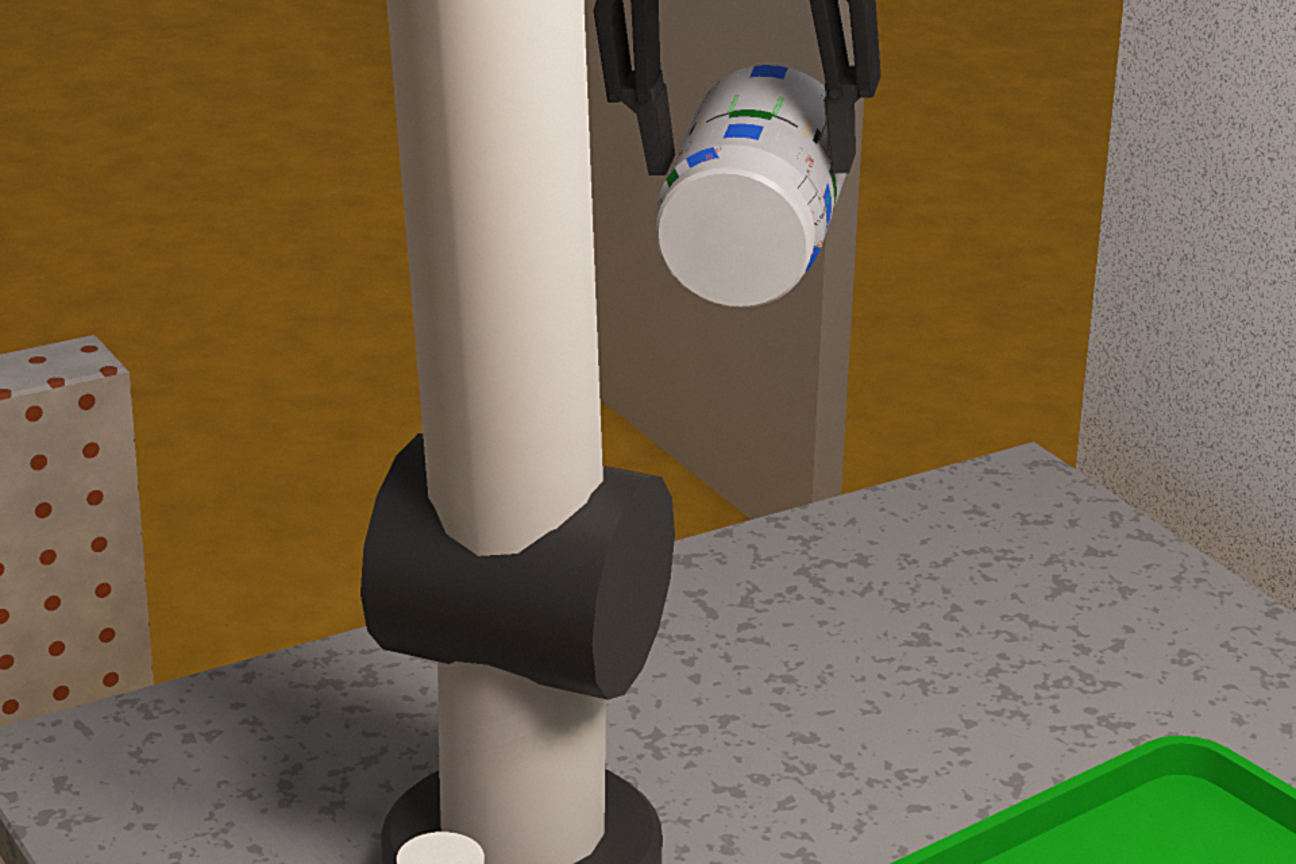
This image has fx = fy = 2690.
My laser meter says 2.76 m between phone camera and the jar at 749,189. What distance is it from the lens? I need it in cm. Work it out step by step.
Depth = 276.0 cm, as given
So the depth is 276.0 cm.
